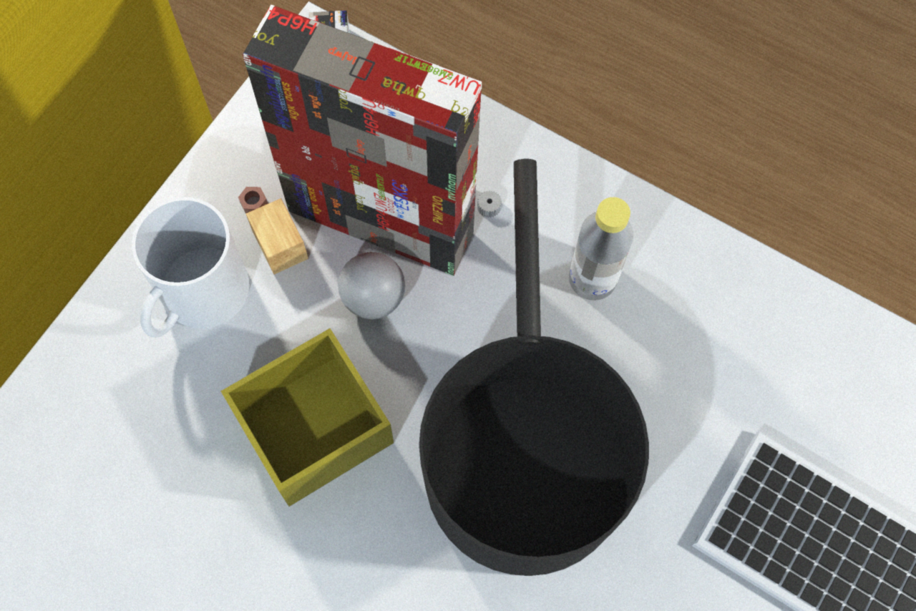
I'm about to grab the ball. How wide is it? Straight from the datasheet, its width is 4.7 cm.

4.7 cm

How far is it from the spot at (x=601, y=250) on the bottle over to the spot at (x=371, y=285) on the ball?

~16.1 cm

